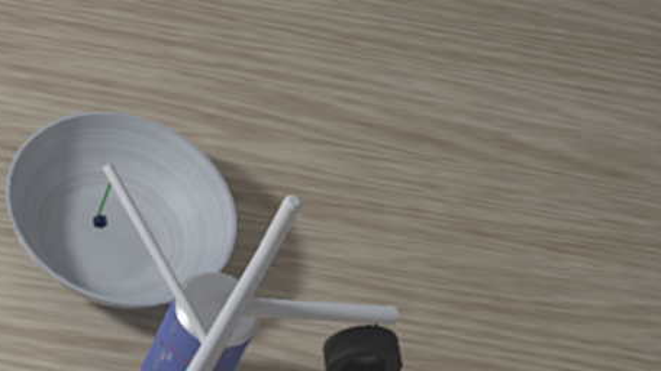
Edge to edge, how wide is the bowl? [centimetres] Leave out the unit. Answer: 18.9
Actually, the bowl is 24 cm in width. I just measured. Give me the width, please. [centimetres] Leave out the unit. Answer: 24
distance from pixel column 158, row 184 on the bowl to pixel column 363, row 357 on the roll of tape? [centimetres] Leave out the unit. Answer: 50.6
